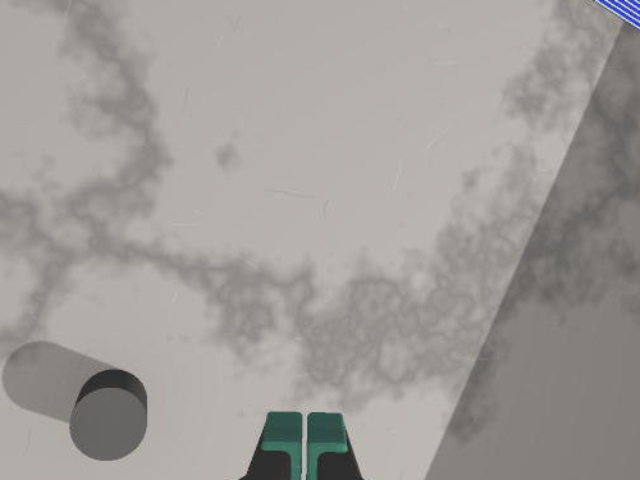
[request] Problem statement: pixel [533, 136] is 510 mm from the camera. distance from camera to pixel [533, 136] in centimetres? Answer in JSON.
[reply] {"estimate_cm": 51}
